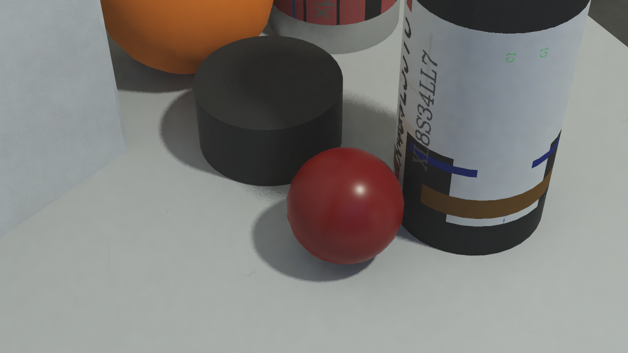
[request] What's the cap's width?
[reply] 54 mm
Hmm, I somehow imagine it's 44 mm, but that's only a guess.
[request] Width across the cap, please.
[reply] 54 mm
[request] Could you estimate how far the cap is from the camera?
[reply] 366 mm
